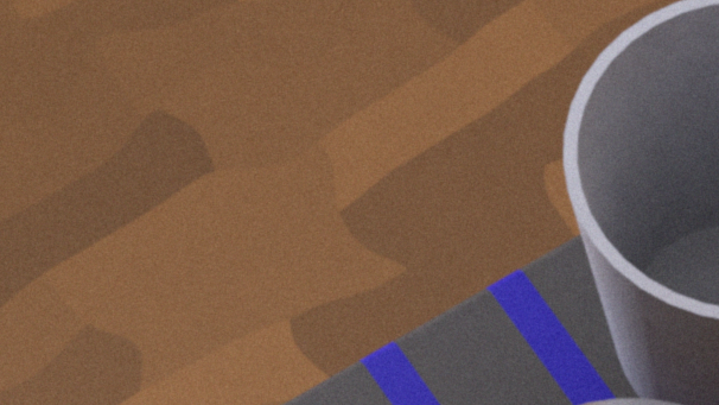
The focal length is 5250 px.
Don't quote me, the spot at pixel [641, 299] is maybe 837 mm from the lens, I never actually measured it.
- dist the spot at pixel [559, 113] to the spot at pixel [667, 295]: 1135 mm
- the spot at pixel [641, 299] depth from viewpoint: 1146 mm
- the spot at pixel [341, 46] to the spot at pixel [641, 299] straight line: 1149 mm
